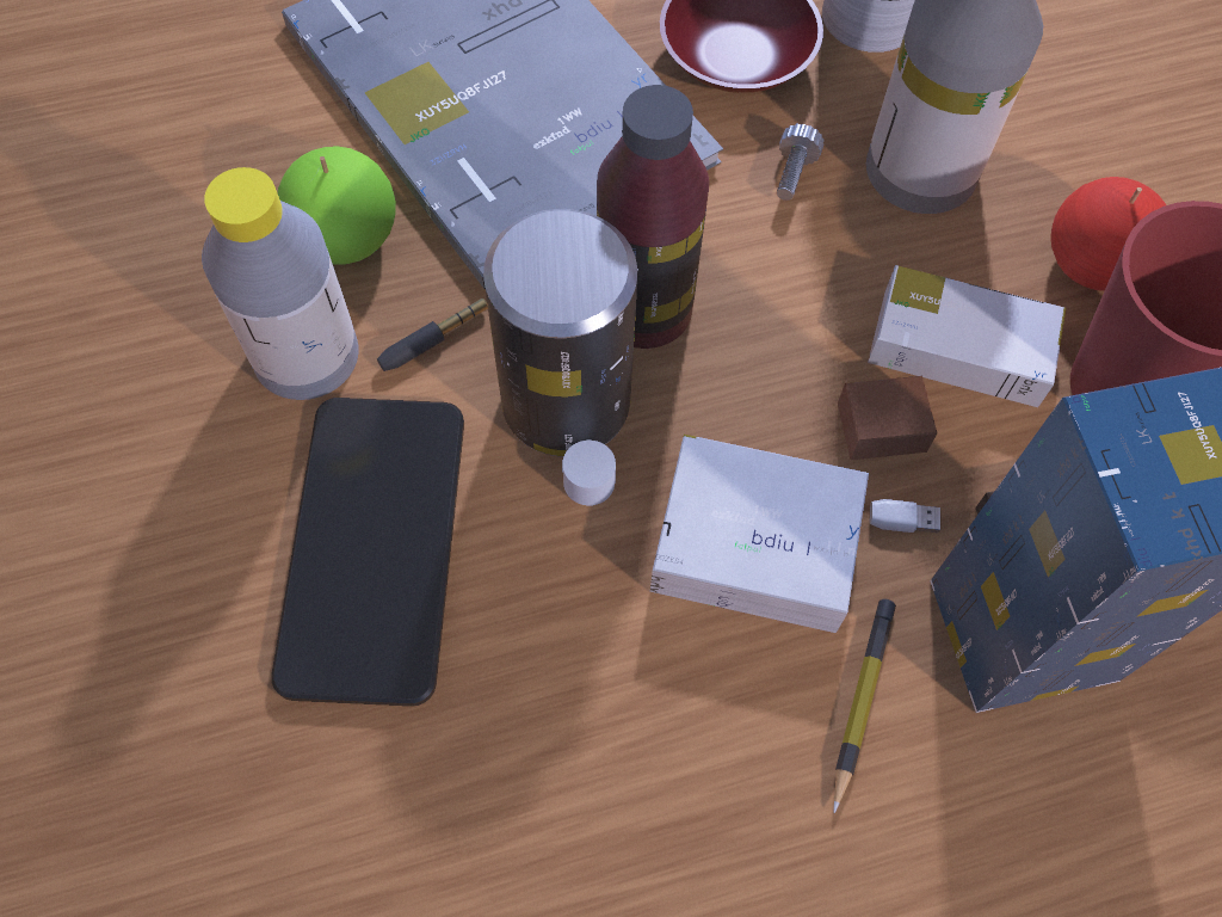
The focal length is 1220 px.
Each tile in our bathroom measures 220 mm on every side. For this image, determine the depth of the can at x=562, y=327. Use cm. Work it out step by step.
Actual size ≈ 6.2 cm
Opposite edges: (492, 333), (634, 333)
Apparent size = 634 − 492 = 142 px
Depth = focal length × actual size / apparent size = 1220 × 6.2 / 142 = 53.3 cm
